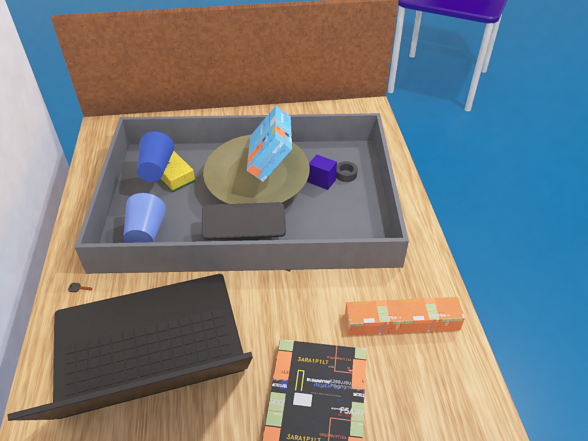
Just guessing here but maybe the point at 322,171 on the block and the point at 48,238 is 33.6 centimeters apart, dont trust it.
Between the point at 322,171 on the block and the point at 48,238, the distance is 68.1 centimeters.
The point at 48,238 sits 131.5 centimeters from the camera.
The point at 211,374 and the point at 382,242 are 38.6 centimeters apart.
